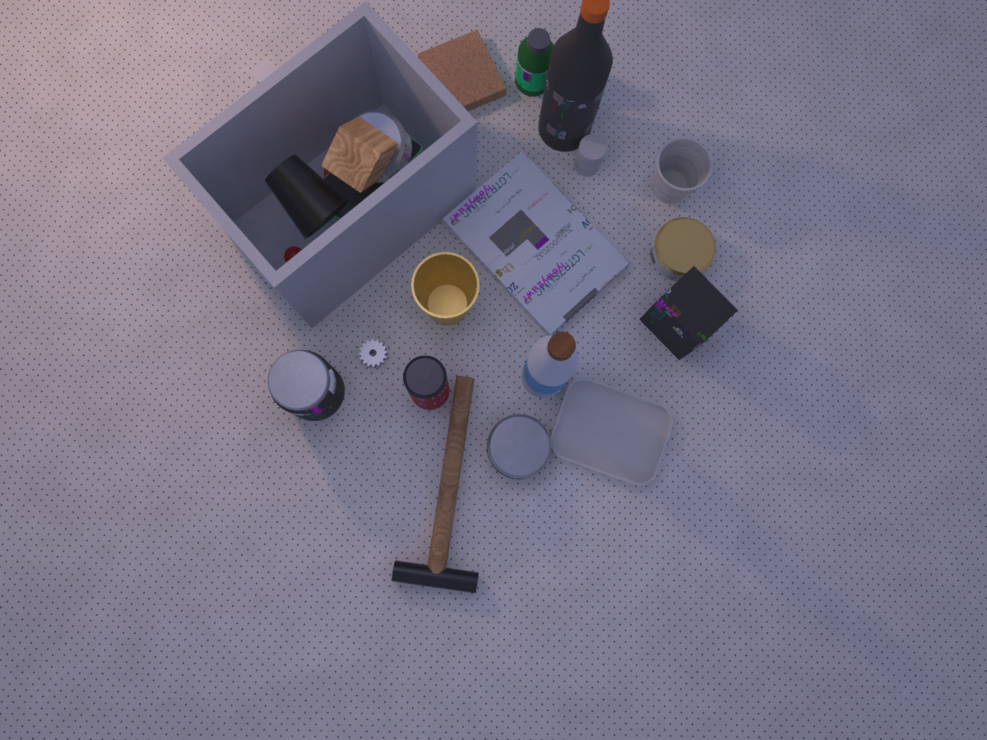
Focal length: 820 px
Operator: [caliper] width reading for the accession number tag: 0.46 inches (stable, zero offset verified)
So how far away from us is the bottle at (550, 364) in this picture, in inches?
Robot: It's roughly 37.1 inches from the lens.
